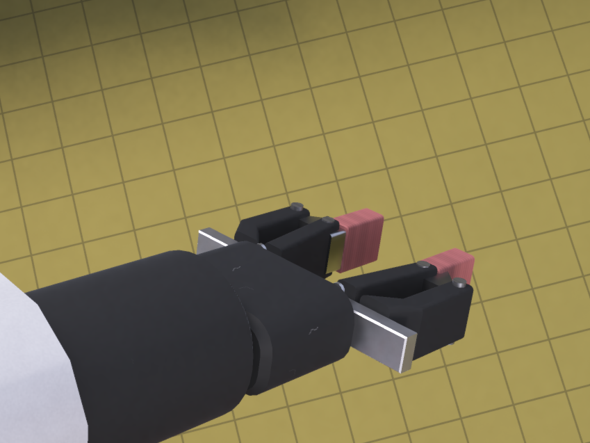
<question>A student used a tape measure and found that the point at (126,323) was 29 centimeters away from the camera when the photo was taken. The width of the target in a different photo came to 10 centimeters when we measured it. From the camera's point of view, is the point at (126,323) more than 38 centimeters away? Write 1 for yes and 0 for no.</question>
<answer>0</answer>
